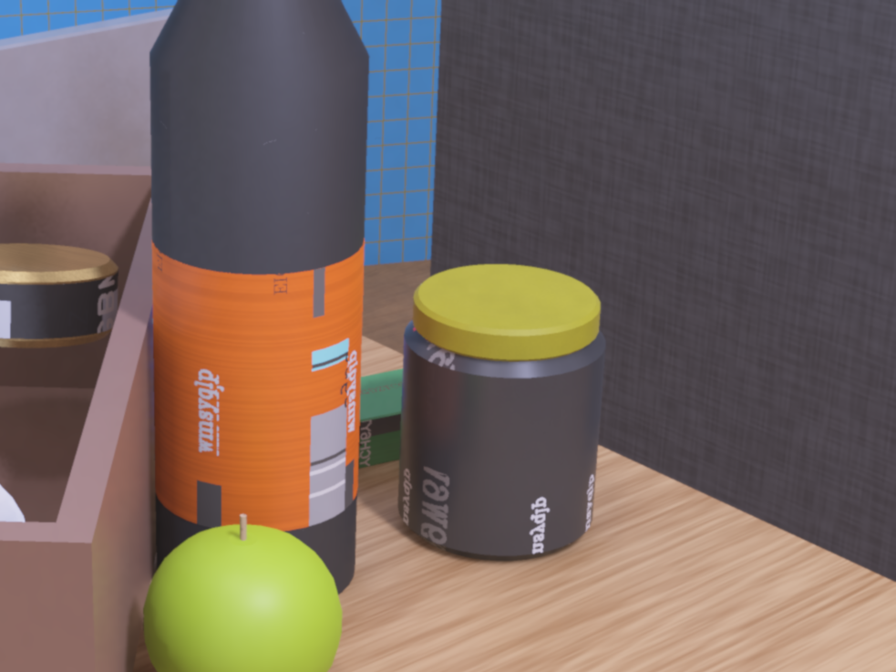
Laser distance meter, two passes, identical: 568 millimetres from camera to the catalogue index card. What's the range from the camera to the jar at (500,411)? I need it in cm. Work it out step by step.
Physical size ≈ 8.8 cm
Opposite edges: (401, 407), (599, 417)
Apparent size = √((599 - 401)² + (417 - 407)²) = 198 px
Focal length ≈ 2180 px
Distance from the camera = focal length × physical size / apparent size = 2180 × 8.8 / 198 = 96.9 cm
